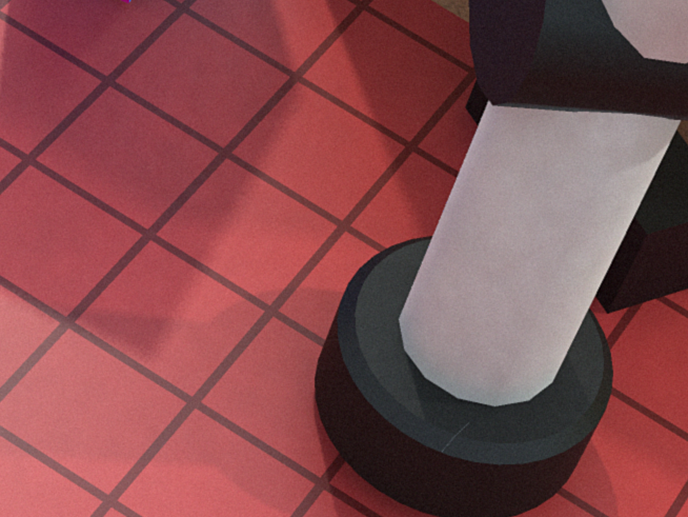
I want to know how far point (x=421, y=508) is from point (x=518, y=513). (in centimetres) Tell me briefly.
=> About 2.8 centimetres, straight-line.
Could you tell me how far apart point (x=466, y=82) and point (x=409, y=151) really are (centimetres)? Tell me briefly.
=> Somewhere around 3.8 centimetres.
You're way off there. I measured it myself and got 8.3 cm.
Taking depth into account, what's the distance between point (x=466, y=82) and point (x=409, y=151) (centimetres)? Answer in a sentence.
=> The stated value is 8.3 centimetres.
